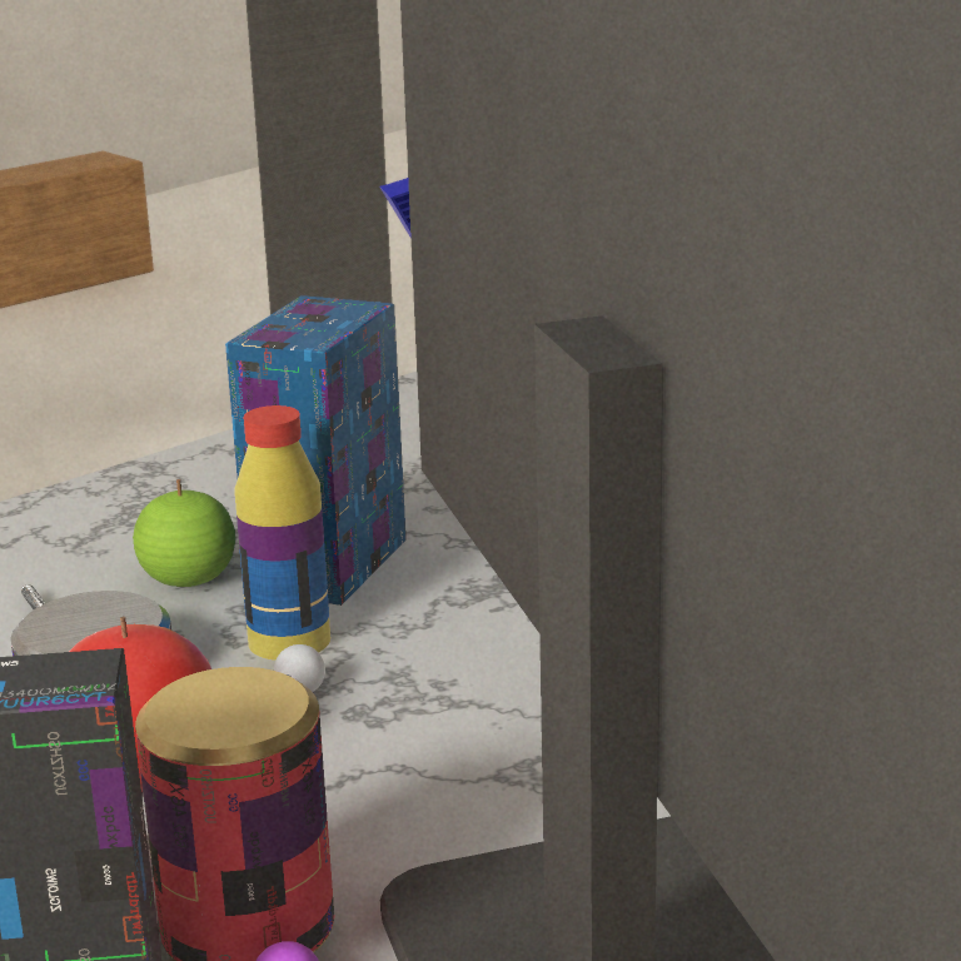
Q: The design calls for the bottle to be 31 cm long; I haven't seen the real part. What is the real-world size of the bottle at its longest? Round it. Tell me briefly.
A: I'd say 13 cm.
